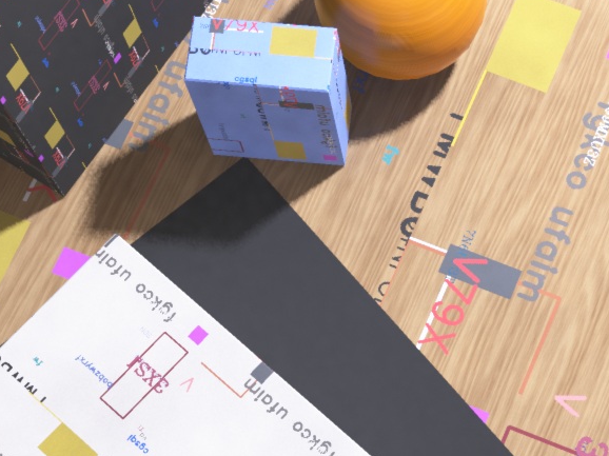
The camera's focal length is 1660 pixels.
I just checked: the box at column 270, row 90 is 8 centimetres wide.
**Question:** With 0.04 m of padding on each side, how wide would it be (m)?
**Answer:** 0.16 m

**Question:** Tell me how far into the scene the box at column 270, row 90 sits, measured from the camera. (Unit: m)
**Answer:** 0.75 m

